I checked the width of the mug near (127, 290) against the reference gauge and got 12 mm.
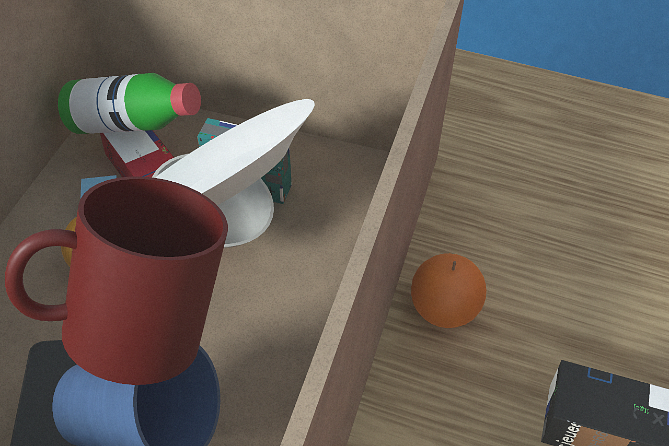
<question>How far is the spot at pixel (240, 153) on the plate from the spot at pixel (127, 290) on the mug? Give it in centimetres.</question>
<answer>Approx. 28 cm</answer>
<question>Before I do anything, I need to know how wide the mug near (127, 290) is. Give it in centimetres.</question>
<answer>12 mm can't be right. It looks like about 12 cm.</answer>
